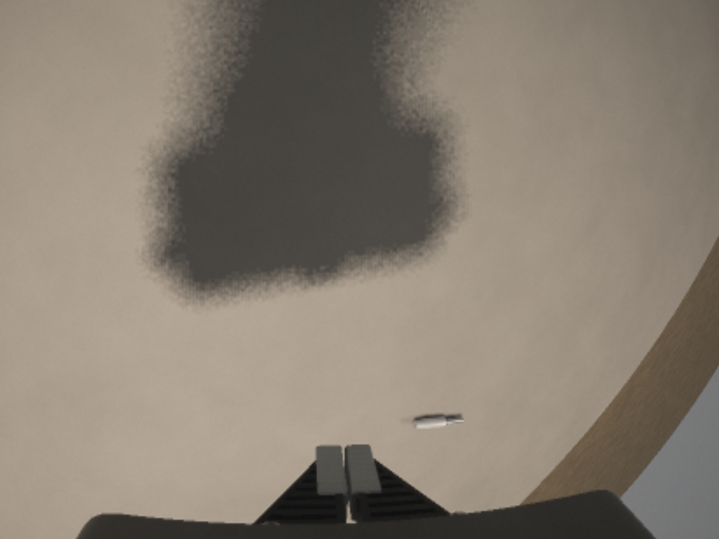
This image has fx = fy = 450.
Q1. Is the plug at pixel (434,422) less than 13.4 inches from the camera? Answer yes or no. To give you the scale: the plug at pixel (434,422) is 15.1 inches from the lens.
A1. no

